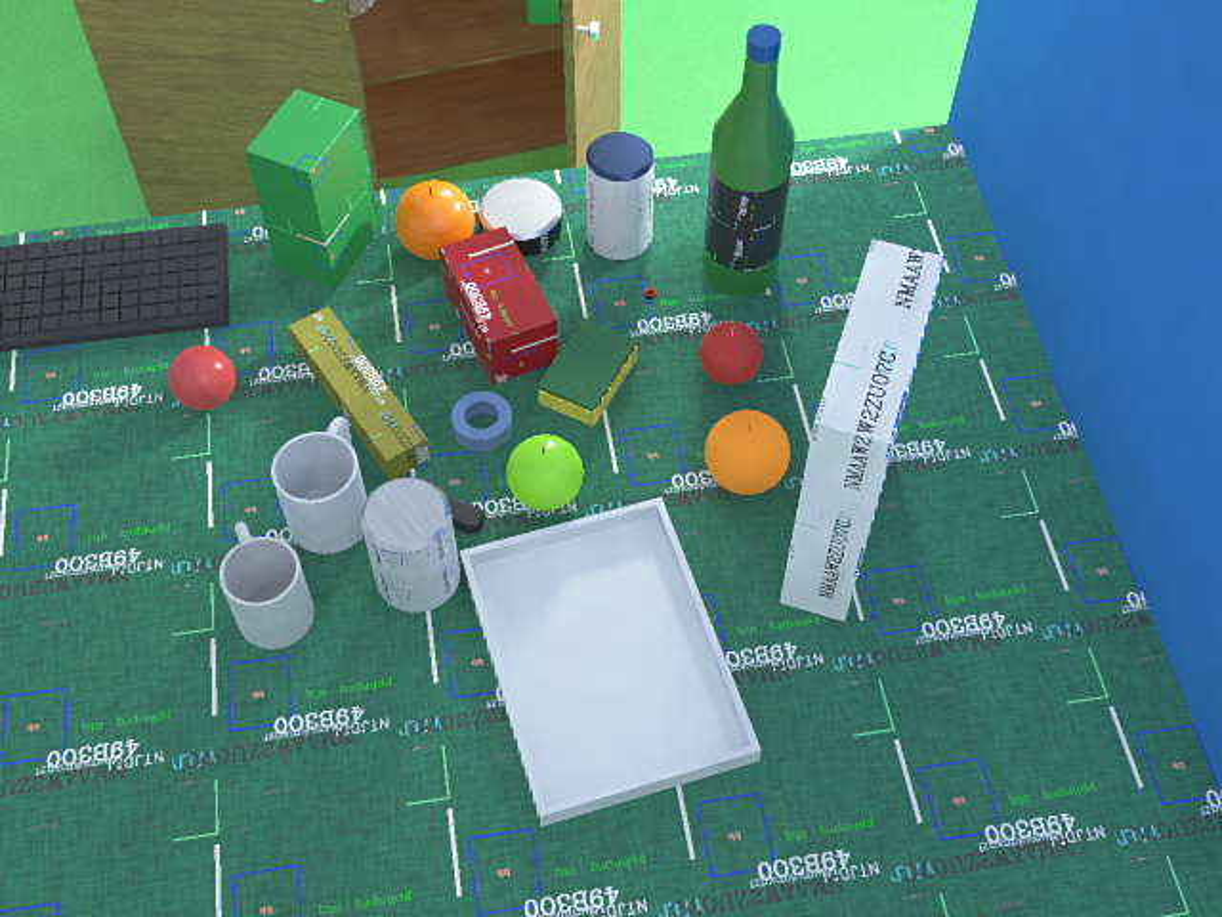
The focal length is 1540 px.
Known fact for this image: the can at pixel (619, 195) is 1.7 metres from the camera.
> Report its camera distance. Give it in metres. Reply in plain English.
The camera is separated from the can at pixel (619, 195) by 1.7 metres.
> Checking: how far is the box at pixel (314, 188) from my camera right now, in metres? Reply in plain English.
Along the camera's viewing axis, the box at pixel (314, 188) is 1.64 metres out.
